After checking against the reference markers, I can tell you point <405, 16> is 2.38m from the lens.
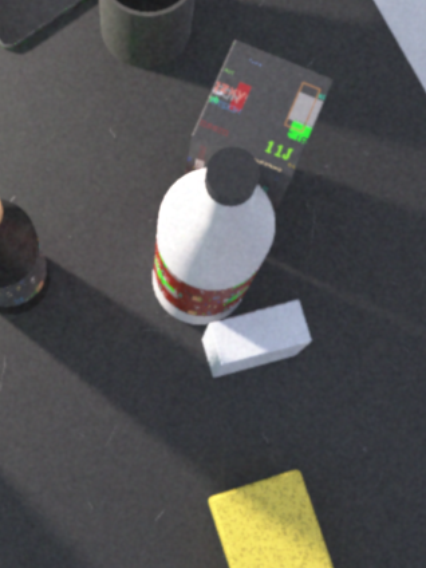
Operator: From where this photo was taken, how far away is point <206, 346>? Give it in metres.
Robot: 1.104m
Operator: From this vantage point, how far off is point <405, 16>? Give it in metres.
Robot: 2.38m
